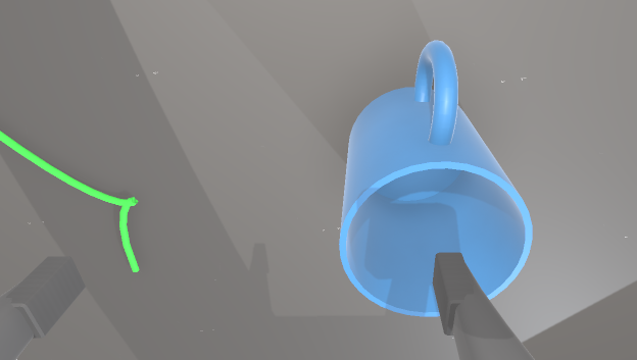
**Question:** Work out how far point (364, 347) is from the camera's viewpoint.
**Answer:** It's about 37.3 cm away.

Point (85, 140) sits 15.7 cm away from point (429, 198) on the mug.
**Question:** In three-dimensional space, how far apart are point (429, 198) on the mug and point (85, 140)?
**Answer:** It comes to 15.7 cm.

